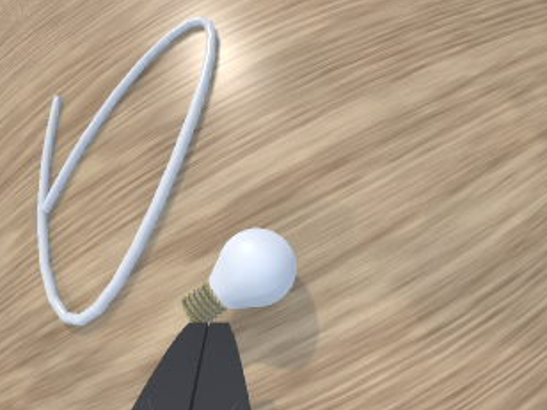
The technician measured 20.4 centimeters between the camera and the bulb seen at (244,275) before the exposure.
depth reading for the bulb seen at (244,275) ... 20.4 centimeters
